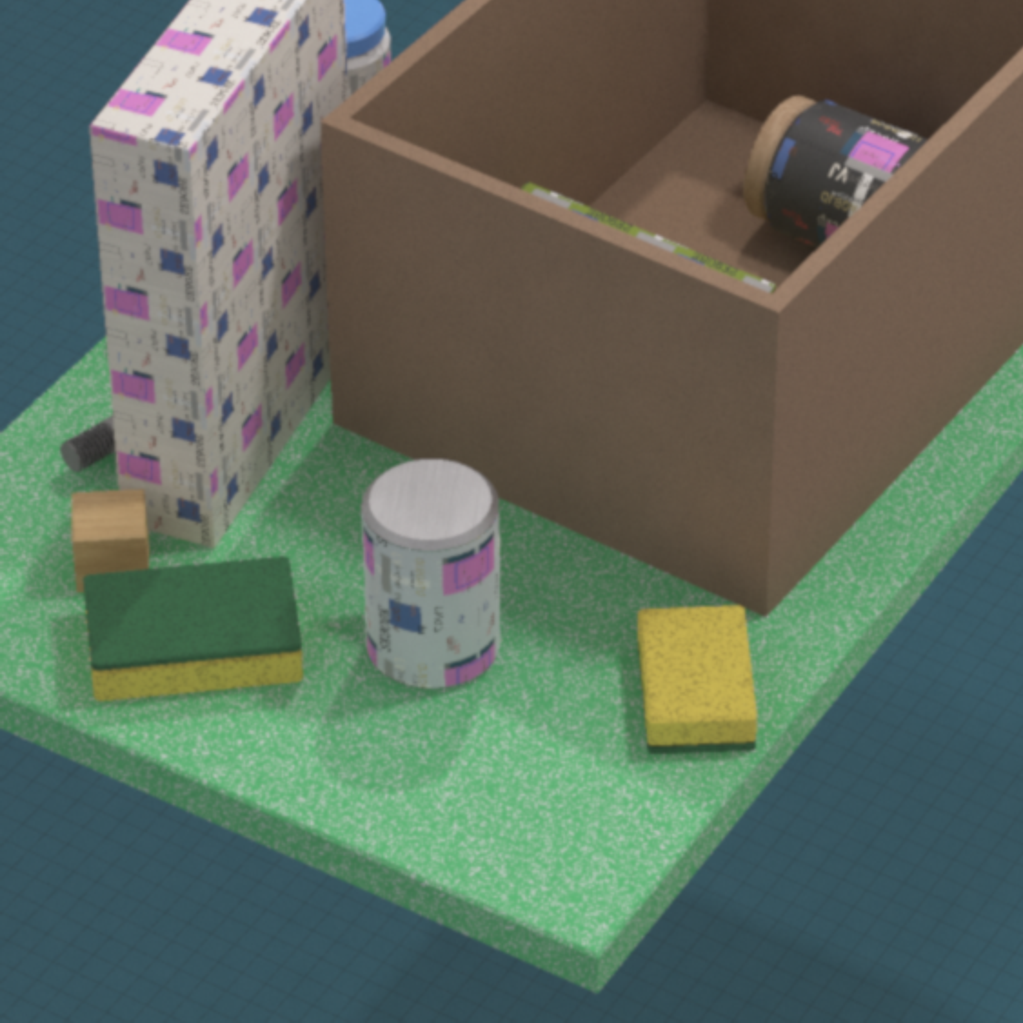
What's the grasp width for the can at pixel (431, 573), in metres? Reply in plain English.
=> About 0.07 m.
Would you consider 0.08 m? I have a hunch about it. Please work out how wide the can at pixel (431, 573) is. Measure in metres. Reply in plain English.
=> Maybe 0.07 m.
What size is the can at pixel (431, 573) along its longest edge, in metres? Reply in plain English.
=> 0.13 m, roughly.
